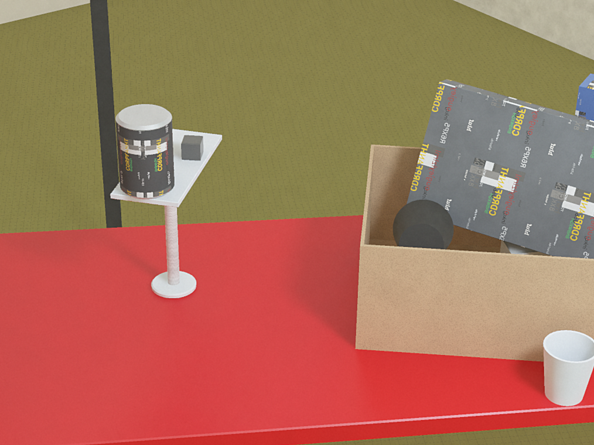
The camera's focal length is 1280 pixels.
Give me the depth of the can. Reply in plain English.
The can sits 1.68m from the camera.
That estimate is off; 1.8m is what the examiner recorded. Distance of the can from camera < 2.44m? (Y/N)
Y
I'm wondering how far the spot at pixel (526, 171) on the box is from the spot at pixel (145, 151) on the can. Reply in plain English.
The segment joining the spot at pixel (145, 151) on the can and the spot at pixel (526, 171) on the box has a length of 0.59m.
